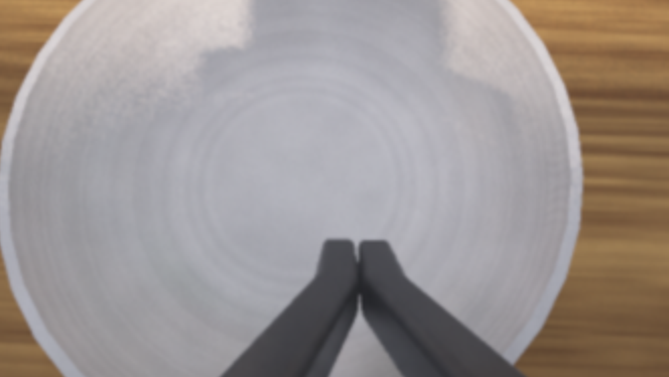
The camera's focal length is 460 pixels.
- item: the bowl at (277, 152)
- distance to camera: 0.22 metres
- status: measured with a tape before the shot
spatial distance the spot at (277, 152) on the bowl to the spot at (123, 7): 0.09 metres
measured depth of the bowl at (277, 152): 0.22 metres
